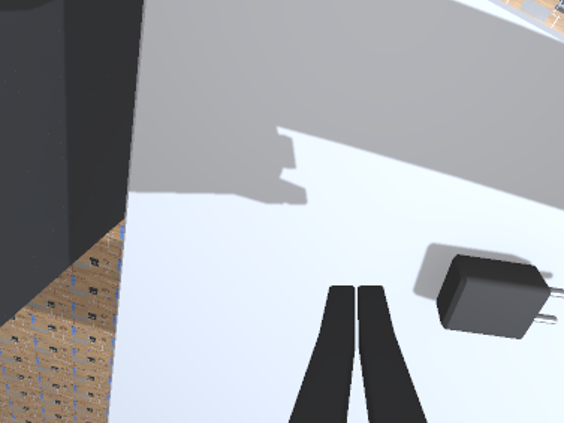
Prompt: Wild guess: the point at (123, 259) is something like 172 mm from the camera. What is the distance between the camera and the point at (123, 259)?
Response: 204 mm

